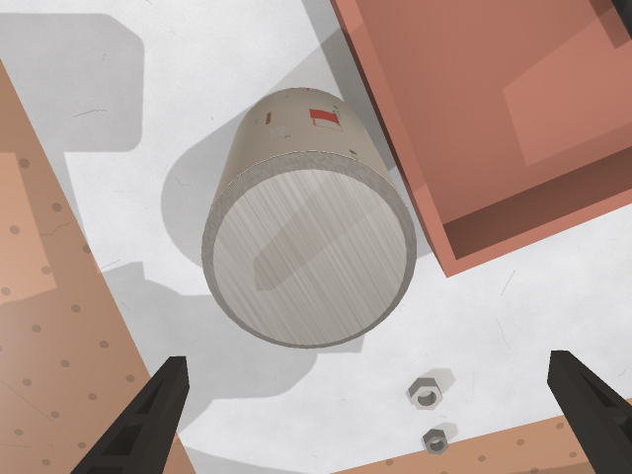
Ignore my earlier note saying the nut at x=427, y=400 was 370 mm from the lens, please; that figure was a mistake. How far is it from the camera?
351 mm.

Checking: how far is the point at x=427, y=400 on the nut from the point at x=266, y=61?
207 mm.

